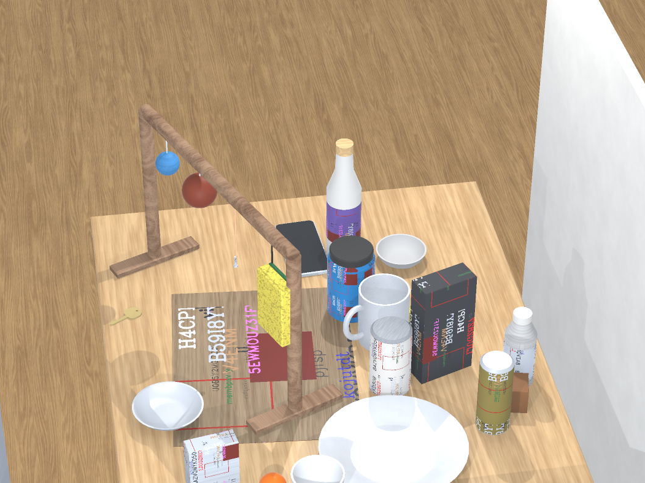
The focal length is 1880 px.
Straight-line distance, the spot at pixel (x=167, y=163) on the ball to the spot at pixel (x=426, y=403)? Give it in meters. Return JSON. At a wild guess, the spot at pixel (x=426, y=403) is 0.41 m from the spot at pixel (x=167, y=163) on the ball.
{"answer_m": 0.57}
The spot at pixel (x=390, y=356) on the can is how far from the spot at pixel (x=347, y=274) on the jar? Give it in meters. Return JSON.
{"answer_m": 0.2}
